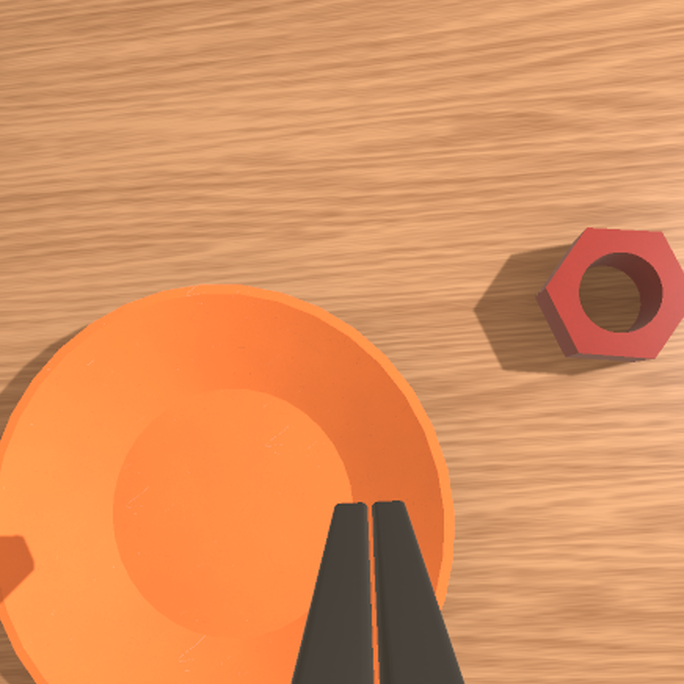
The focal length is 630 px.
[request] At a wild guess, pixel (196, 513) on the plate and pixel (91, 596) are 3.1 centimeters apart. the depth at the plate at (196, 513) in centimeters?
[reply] It's roughly 21.6 centimeters from the lens.
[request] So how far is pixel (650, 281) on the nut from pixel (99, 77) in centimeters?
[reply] I'd say 20.6 centimeters.
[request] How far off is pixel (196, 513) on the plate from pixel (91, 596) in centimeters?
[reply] Close to 4.3 centimeters.
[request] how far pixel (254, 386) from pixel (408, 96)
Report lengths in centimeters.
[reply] roughly 11.4 centimeters
